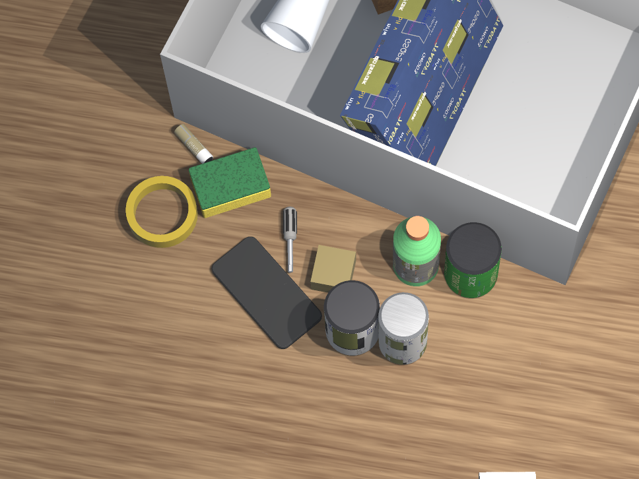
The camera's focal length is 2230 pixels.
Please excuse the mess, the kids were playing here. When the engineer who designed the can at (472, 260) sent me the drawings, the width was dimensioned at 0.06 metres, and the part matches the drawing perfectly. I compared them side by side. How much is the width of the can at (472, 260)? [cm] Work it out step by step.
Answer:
Actual span = 6.0 cm (as stated)
There's nothing to calculate: the width is 6.0 cm.
